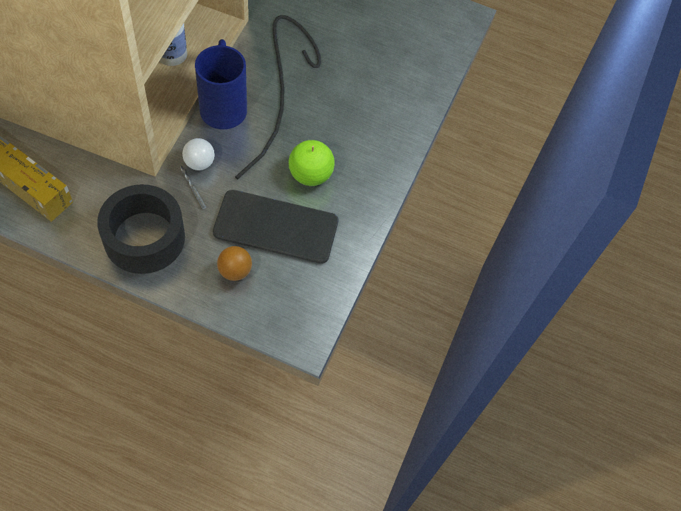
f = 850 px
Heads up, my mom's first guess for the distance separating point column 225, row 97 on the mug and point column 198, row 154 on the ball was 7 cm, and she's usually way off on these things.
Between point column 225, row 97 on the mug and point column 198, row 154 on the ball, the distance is 8 cm.
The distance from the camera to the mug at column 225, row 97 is 114 cm.
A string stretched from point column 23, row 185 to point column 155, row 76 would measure 25 cm.
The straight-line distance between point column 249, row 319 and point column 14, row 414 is 92 cm.
